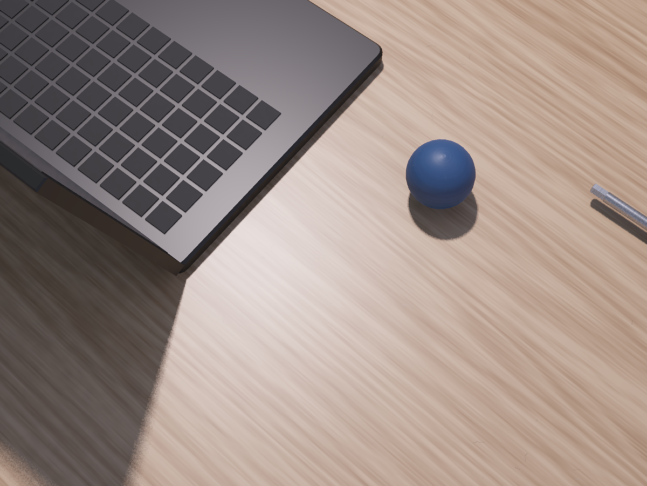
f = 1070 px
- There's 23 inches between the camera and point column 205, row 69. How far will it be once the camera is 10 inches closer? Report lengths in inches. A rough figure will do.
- 13 inches
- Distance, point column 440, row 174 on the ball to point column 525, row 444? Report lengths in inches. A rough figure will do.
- around 5 inches
